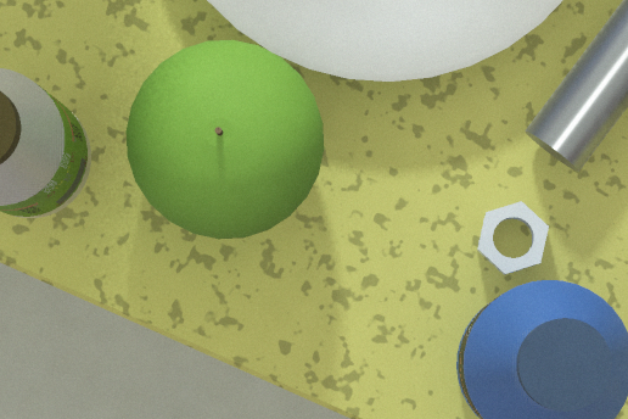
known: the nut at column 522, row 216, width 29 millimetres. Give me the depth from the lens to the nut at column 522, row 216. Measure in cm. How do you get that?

Real size = 2.9 cm (your figure)
Opposite edges: (485, 213), (539, 262)
Size in the image = √((539 − 485)² + (262 − 213)²) = 73 px
Focal length ≈ 2810 px
Depth = focal length × real size / size in the image = 2810 × 2.9 / 73 = 111.6 cm
